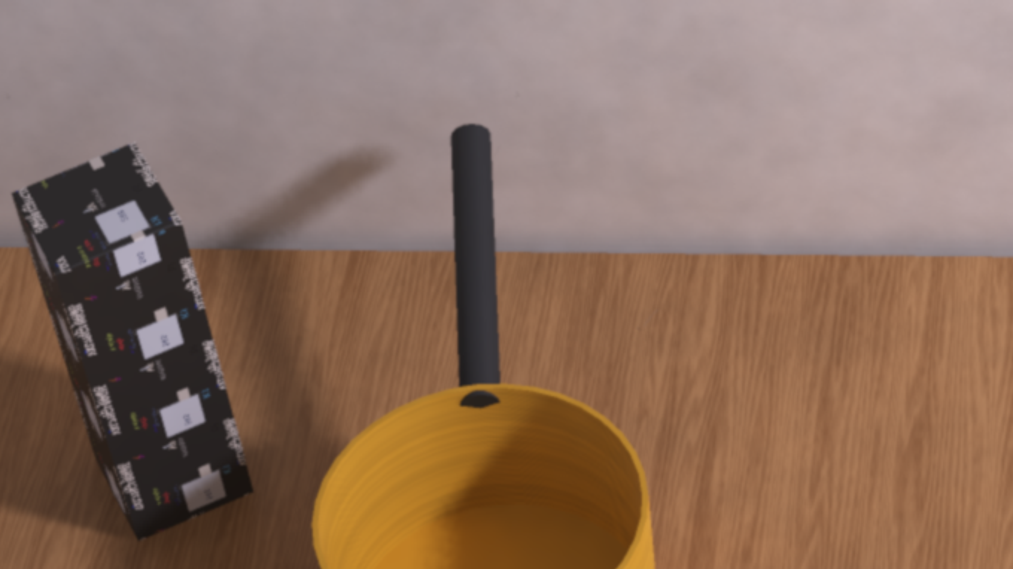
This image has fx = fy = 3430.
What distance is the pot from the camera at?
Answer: 1.84 m.
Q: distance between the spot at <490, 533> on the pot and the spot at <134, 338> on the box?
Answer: 0.22 m.
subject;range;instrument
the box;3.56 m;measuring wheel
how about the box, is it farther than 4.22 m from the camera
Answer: No.
